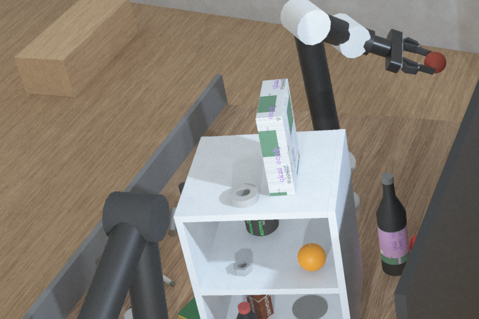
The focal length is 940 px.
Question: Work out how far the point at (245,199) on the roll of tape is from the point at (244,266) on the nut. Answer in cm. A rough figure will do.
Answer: 25

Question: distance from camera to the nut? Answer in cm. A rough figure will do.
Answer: 224

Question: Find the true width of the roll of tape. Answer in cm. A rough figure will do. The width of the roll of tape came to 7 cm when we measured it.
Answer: 7

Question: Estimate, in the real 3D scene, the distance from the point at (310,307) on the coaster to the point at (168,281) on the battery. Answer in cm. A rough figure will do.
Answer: 46

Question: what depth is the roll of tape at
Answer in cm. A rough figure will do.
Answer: 225

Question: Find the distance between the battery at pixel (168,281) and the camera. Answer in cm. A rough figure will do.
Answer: 284

